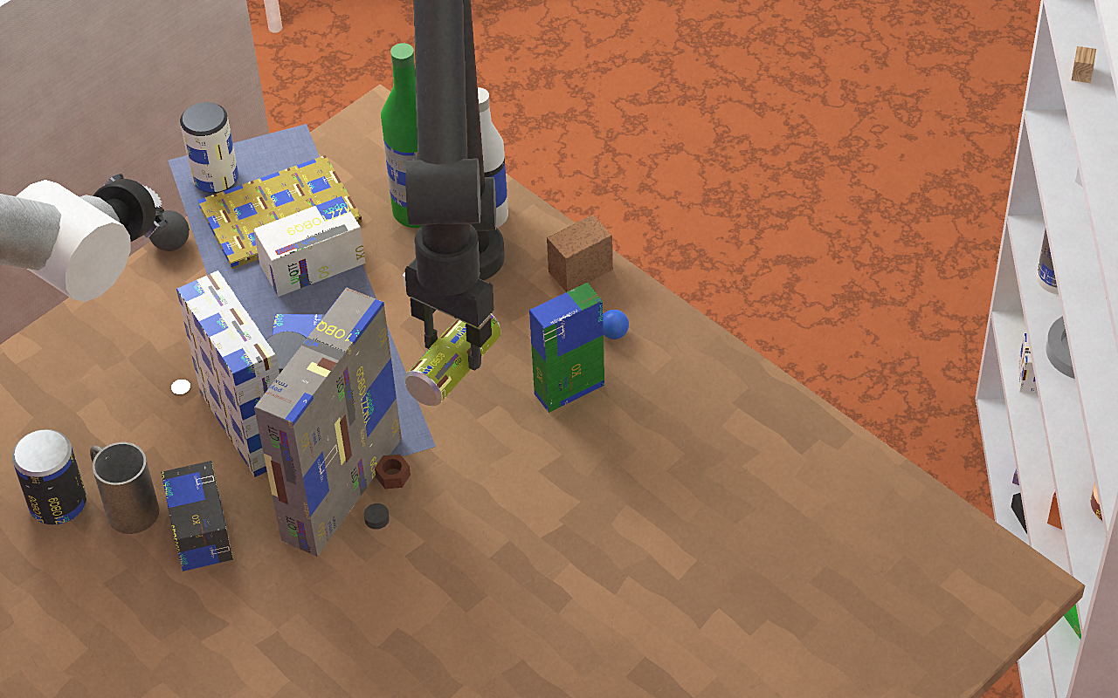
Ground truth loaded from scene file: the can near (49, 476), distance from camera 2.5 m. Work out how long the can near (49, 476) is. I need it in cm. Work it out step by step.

Distance from the camera = 250.0 cm (your figure)
Endpoints: (34, 431), (64, 522)
Apparent size = √((64 - 34)² + (522 - 431)²) = 96 px
Focal length ≈ 2400 px
Physical size = distance from the camera · apparent size / focal length = 250.0 · 96 / 2400 = 10.0 cm
